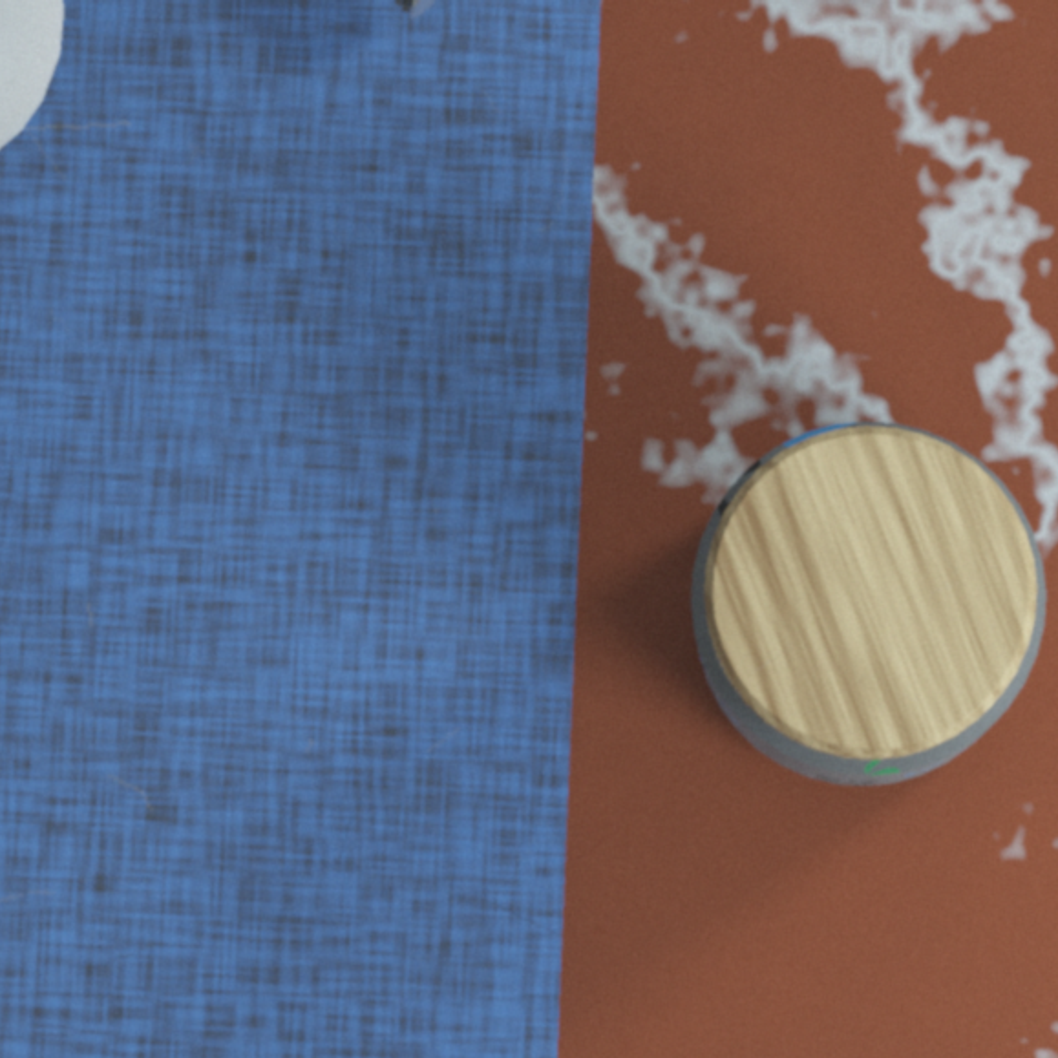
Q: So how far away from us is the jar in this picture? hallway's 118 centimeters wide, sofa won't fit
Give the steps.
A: Real span ≈ 7.9 cm
Opposite edges: (691, 603), (1044, 603)
Span in pixels = 1044 − 691 = 353 px
Focal length ≈ 4350 px
Depth = focal length × real span / span in pixels = 4350 × 7.9 / 353 = 97.4 cm
